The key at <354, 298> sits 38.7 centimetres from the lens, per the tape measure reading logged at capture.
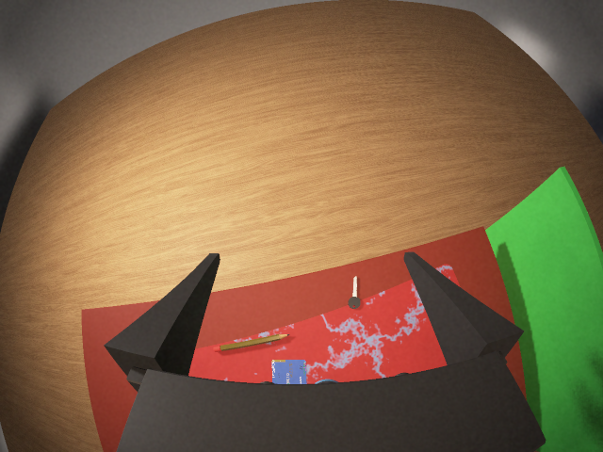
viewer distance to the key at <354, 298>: 38.7 centimetres
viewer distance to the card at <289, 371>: 35.3 centimetres
